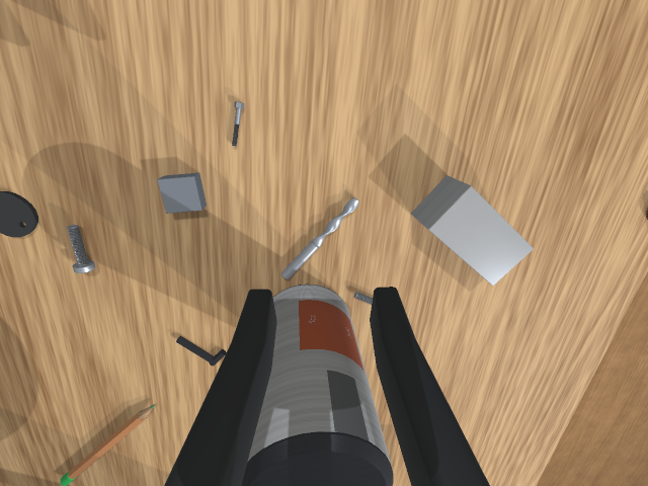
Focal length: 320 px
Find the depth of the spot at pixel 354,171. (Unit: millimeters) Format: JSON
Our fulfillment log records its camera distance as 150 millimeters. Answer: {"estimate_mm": 150}
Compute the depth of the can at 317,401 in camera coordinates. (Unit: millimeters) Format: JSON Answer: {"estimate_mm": 100}
